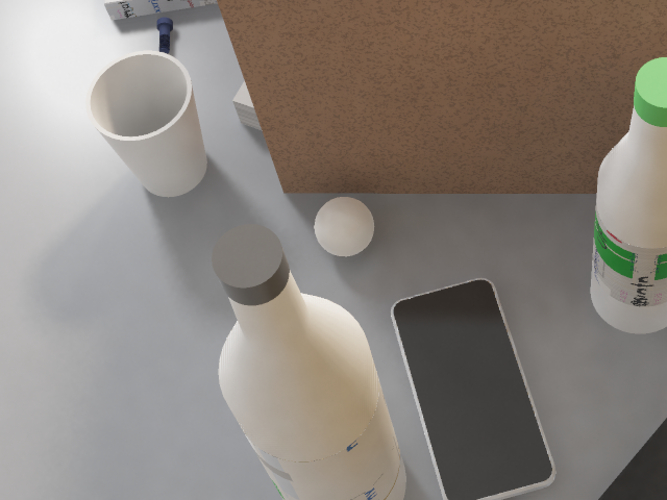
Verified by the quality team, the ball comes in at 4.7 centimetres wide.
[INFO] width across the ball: 4.7 centimetres
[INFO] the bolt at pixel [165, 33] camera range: 119.9 centimetres
